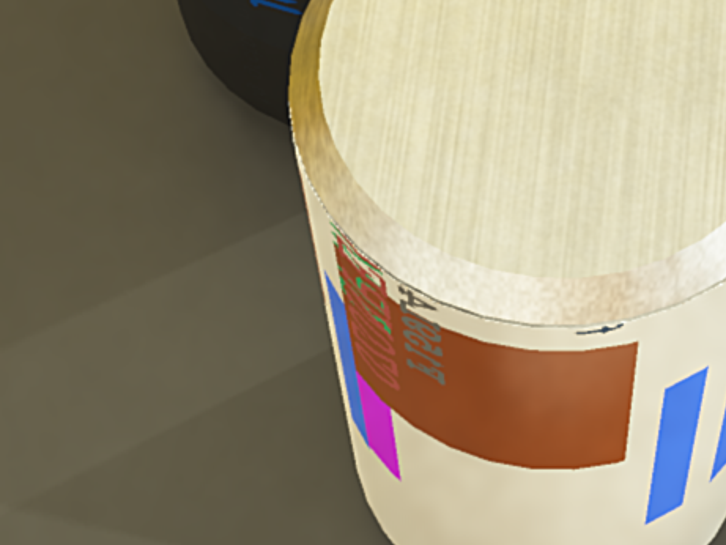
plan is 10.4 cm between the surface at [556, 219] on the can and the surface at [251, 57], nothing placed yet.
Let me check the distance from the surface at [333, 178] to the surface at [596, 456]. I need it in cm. The distance is about 5.8 cm.
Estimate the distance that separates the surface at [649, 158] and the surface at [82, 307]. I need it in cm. Close to 15.8 cm.
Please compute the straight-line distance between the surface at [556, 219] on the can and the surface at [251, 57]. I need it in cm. Around 13.7 cm, point to point.
